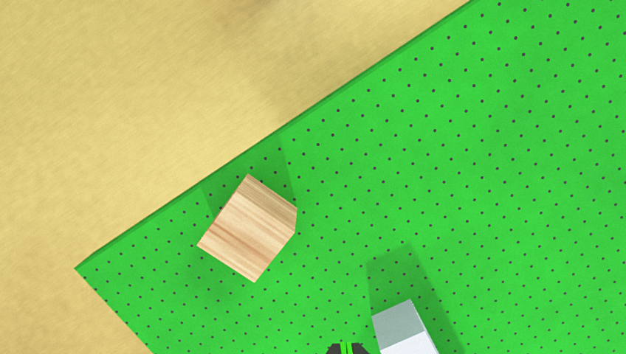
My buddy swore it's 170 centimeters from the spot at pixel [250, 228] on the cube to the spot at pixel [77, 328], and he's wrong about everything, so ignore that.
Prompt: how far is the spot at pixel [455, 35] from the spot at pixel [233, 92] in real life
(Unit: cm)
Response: 87.8

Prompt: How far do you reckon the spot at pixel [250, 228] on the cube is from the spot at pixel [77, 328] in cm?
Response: 135.4

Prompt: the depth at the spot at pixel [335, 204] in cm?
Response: 26

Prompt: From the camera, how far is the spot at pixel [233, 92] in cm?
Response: 103.7

